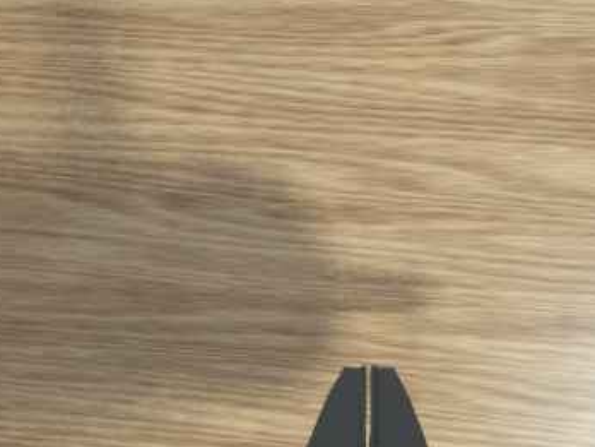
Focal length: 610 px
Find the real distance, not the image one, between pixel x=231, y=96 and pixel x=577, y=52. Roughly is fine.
About 11 cm, straight-line.

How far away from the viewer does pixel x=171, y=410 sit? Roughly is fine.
Its depth is about 21 cm.

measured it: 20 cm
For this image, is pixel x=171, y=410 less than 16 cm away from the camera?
no

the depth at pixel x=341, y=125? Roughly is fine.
The depth is 19 cm.

